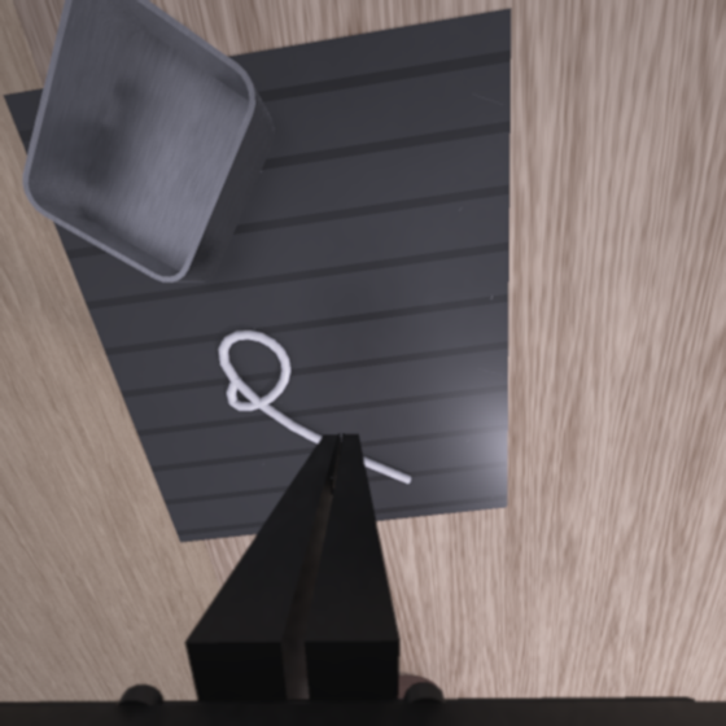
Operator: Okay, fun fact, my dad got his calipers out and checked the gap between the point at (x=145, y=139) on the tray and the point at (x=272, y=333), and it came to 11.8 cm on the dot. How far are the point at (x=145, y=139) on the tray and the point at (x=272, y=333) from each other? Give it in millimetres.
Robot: 118 millimeters
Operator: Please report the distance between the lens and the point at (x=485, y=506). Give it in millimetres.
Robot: approximately 211 millimeters
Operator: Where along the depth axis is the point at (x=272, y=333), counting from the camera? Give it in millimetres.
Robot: approximately 175 millimeters
